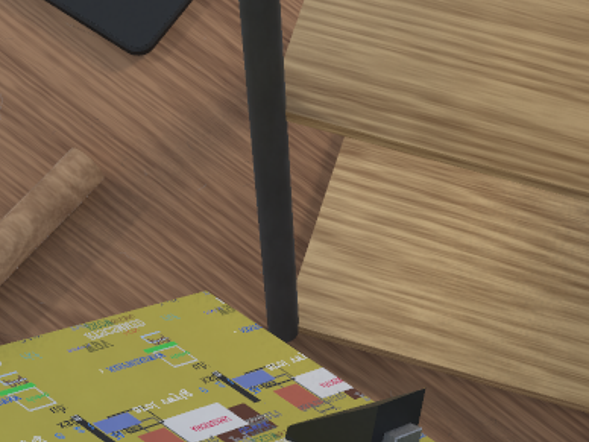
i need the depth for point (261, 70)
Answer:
That's 1112 mm.
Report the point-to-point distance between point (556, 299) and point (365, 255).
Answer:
That's roughly 107 mm.
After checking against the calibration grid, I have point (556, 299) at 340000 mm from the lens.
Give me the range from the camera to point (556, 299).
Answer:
It looks closer to 1409 mm, so I'd double-check that 340000 mm.
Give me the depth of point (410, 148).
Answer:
1158 mm or so.
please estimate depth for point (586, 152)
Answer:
It's roughly 1151 mm from the lens.
